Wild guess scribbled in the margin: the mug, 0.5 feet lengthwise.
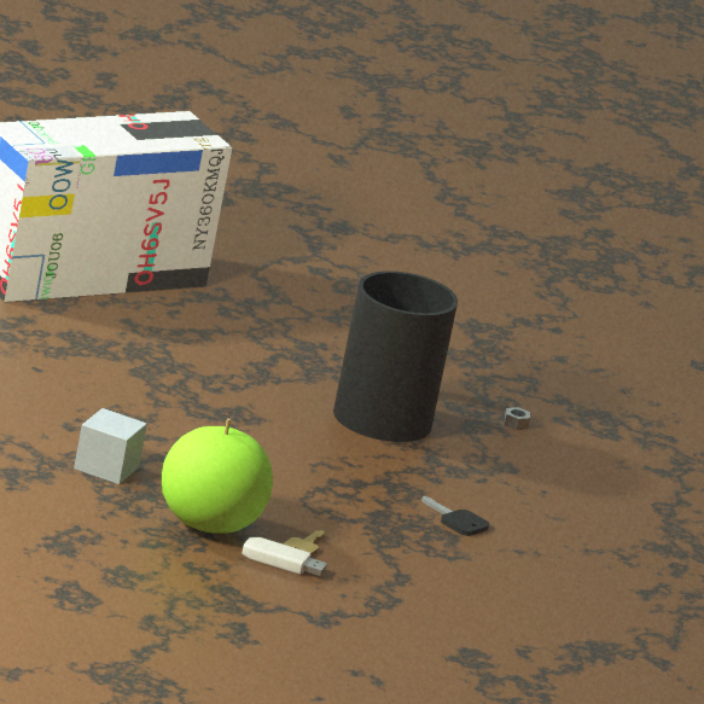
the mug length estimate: 0.4 feet
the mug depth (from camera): 13.5 feet
